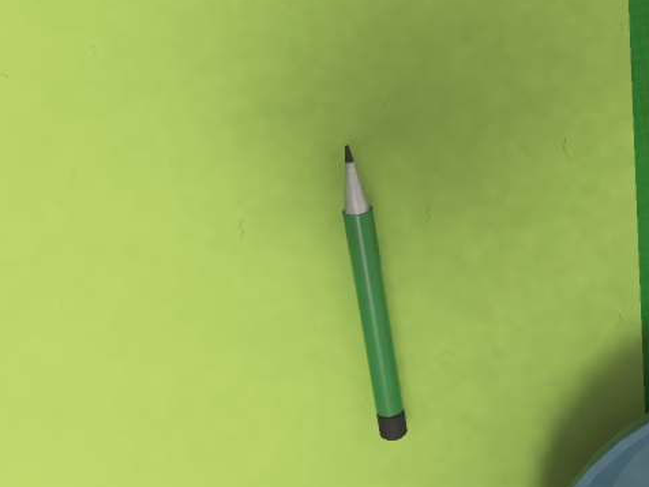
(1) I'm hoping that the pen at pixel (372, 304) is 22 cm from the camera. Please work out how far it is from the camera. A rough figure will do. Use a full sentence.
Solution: Relative to the camera, the pen at pixel (372, 304) sits at a depth of 26 cm.
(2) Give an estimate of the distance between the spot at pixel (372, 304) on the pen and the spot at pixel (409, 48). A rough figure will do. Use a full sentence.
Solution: Measured point to point, the spot at pixel (372, 304) on the pen and the spot at pixel (409, 48) are 7 cm apart.
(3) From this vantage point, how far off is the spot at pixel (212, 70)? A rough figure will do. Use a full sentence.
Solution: The camera depth at the spot at pixel (212, 70) is 24 cm.
